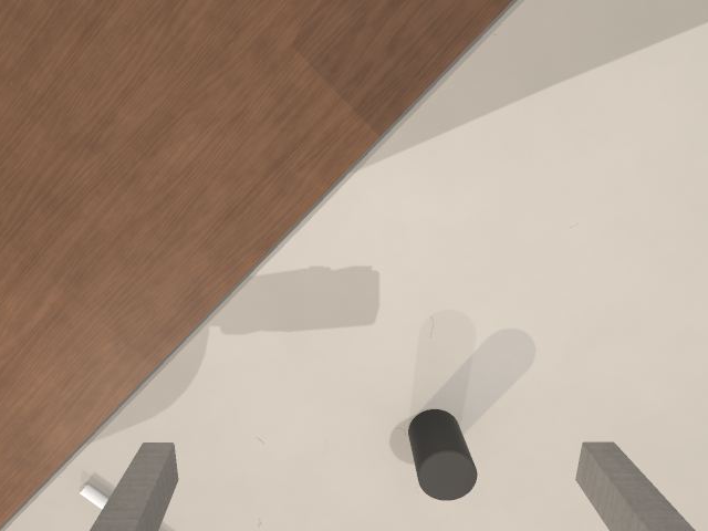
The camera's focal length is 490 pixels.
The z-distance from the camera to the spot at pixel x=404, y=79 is 35 inches.
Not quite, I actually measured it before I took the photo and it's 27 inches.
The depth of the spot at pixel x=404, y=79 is 27 inches.
